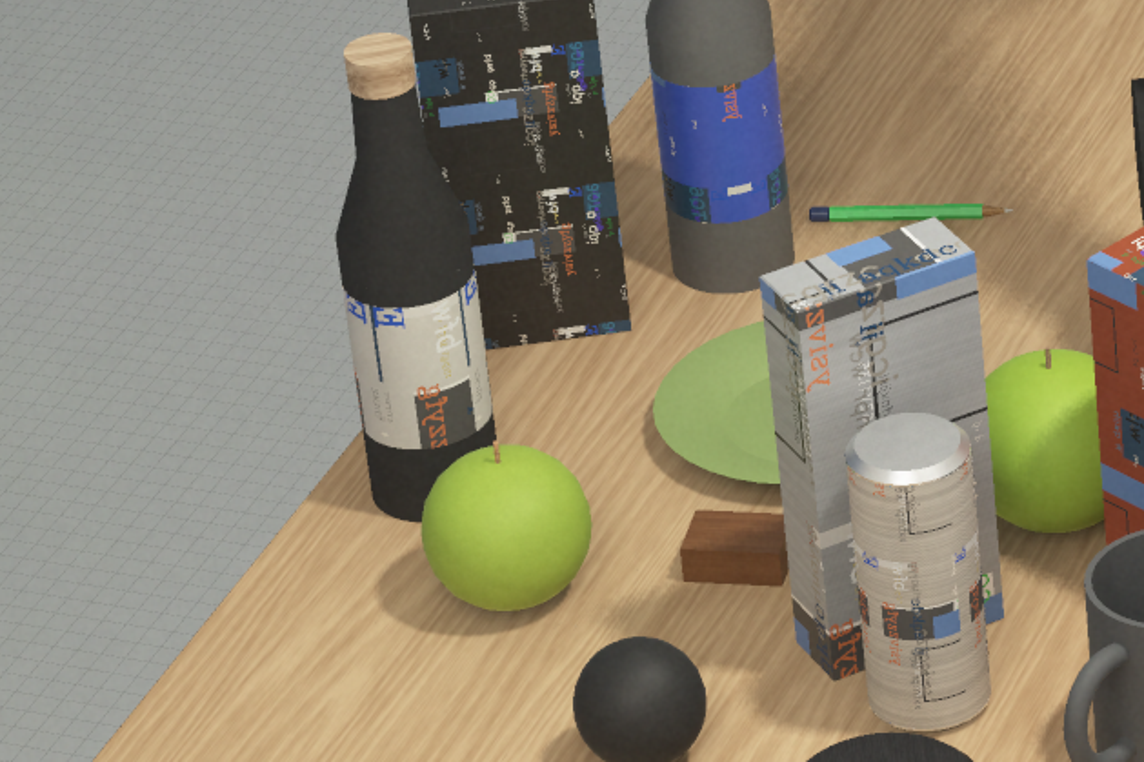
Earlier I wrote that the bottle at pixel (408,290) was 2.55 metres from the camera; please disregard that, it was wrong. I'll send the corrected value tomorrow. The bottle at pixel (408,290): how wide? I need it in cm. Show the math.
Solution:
Distance from the camera ≈ 259.6 cm
Edge pixels: (342, 285), (473, 266)
Size in pixels = √((473 − 342)² + (285 − 266)²) = 132 px
Focal length ≈ 5800 px
True size = distance from the camera × size in pixels ÷ focal length = 259.6 × 132 ÷ 5800 = 5.9 cm
